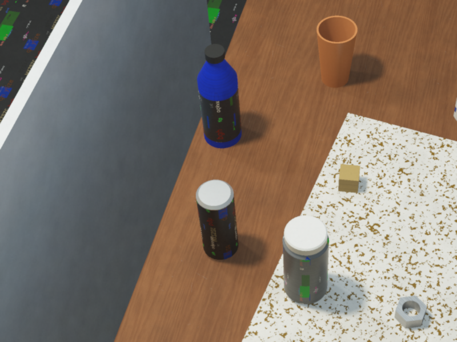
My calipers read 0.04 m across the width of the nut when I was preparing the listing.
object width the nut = 0.04 m.
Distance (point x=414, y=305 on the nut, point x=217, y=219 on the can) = 0.31 m.
